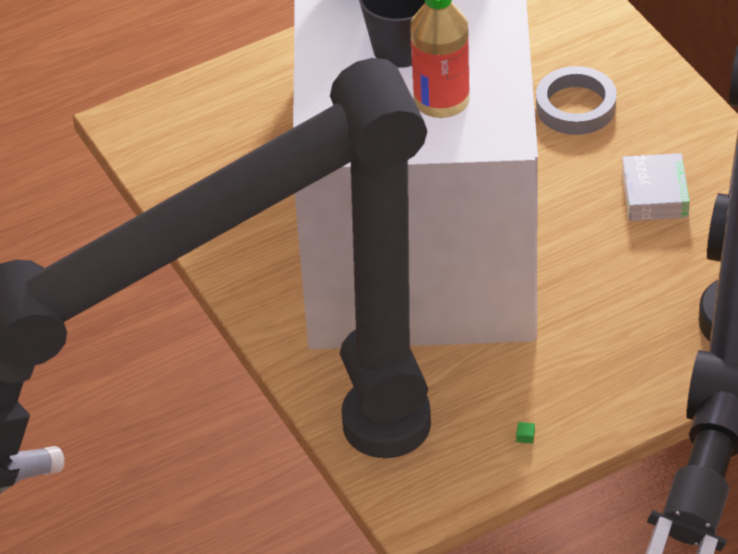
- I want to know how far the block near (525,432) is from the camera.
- 3.16 m.
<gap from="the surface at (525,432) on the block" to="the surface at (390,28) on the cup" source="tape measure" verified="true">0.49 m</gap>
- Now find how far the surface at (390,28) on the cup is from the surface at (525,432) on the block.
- 0.49 m.
